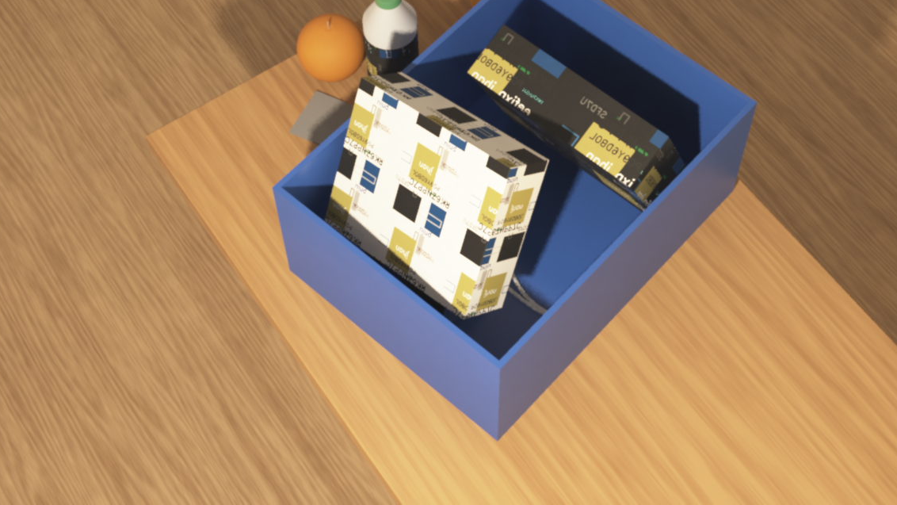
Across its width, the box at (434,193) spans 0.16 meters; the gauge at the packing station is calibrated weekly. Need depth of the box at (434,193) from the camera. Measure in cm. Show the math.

Real size ≈ 16.0 cm (from the question)
Opposite edges: (344, 143), (520, 248)
Size in the image = √((520 - 344)² + (248 - 143)²) = 205 px
Focal length ≈ 1520 px
Distance = focal length × real size / size in the image = 1520 × 16.0 / 205 = 118.6 cm
